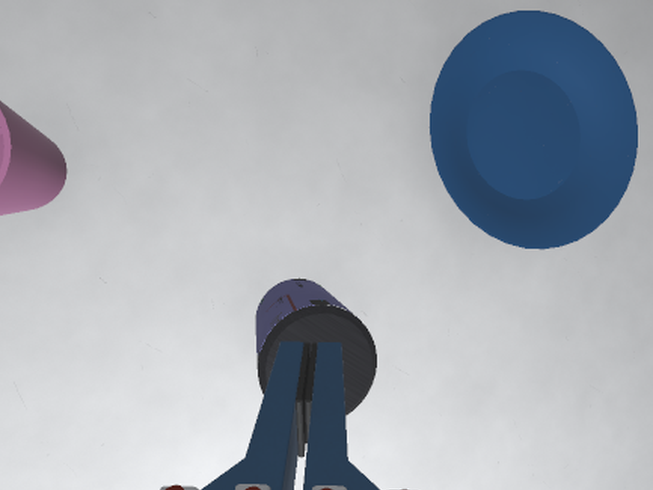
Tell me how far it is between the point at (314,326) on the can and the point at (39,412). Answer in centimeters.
23 centimetres
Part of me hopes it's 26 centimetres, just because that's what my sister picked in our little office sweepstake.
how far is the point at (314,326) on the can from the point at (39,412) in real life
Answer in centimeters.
Just about 23 centimetres.
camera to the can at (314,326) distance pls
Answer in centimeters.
22 centimetres.
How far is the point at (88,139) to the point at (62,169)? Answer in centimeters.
That's roughly 3 centimetres.
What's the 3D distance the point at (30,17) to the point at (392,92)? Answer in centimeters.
Just about 28 centimetres.
